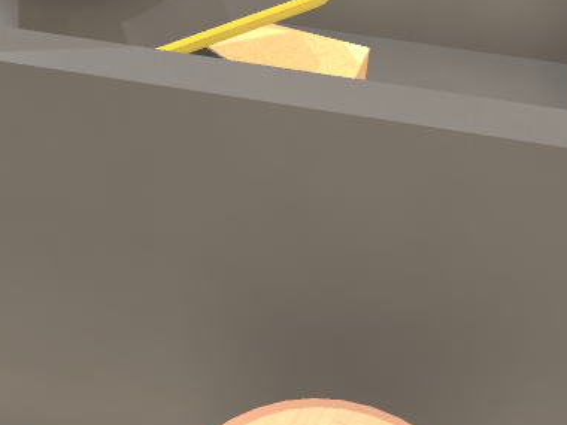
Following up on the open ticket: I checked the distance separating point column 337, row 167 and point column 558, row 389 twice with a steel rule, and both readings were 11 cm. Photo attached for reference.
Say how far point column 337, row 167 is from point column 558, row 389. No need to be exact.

The stated value is 11 cm.

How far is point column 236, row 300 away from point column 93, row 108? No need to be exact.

I get 8 cm.

